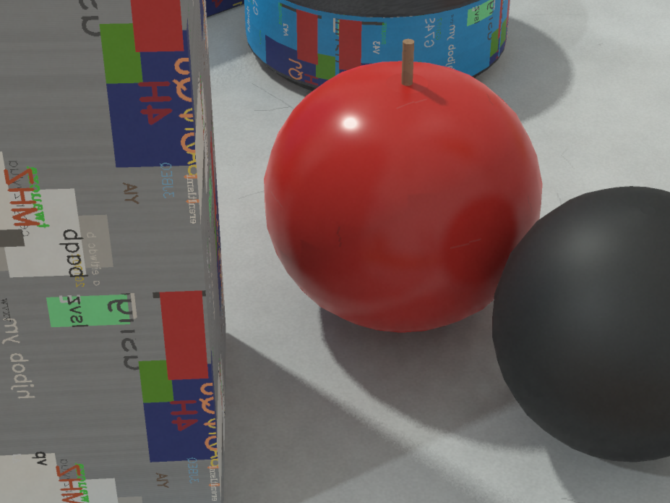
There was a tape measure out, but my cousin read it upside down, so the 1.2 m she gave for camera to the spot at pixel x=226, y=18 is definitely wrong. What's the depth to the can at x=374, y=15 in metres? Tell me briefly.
Roughly 0.381 meters.
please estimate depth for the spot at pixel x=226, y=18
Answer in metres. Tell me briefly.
Its depth is about 0.447 meters.
